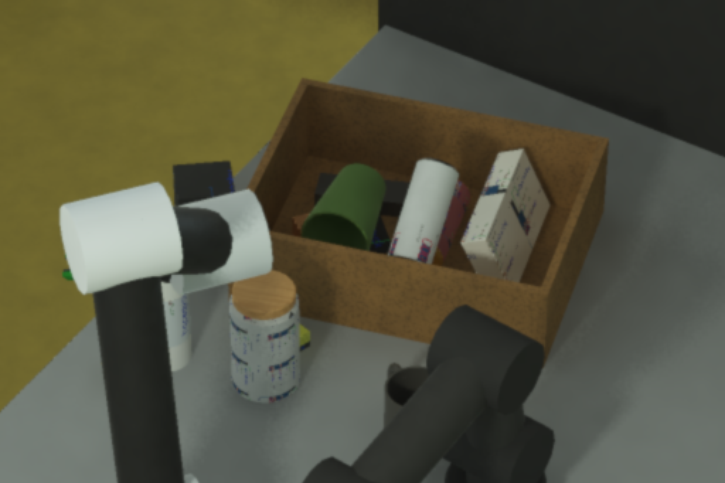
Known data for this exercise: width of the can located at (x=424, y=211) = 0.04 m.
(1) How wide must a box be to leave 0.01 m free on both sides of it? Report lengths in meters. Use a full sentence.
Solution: Going by the figure you gave, it's 0.06 m.
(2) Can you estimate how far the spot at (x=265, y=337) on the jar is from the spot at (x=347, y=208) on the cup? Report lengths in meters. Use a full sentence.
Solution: The 3D distance between the spot at (x=347, y=208) on the cup and the spot at (x=265, y=337) on the jar comes to 0.18 m.
